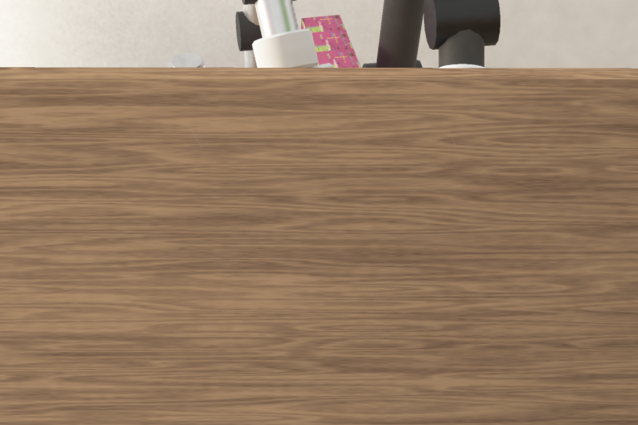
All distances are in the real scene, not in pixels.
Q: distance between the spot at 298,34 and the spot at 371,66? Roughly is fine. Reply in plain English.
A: The vector from the spot at 298,34 to the spot at 371,66 has a length of 0.5 m.
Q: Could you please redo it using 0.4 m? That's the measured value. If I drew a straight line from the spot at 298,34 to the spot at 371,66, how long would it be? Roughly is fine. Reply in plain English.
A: In the real scene, the spot at 298,34 and the spot at 371,66 are separated by 0.4 m, point to point.
